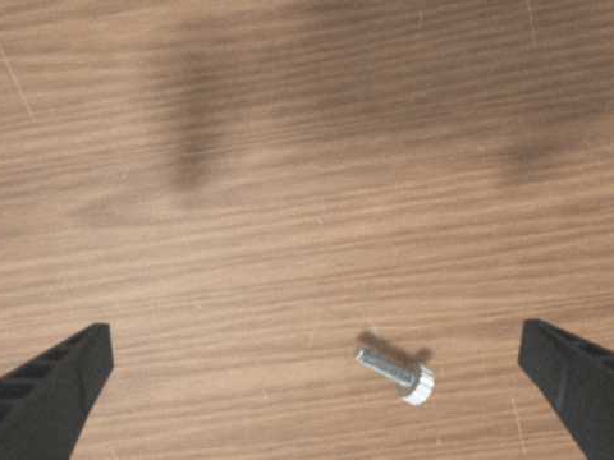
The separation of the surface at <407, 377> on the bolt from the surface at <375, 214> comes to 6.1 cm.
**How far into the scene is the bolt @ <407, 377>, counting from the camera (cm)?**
18.5 cm.

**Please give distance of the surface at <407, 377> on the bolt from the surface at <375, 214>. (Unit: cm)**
6.1 cm.

